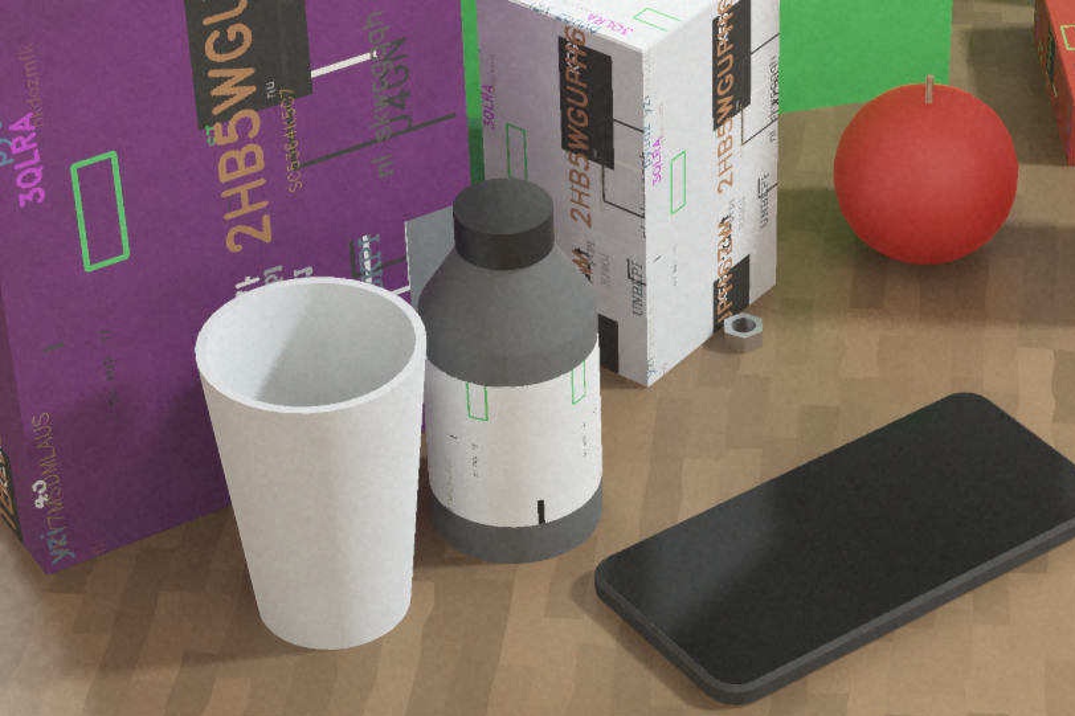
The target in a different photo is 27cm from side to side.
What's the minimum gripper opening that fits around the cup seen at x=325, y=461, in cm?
approximately 5.7cm

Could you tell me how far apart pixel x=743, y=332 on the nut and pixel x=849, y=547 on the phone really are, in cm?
approximately 12cm

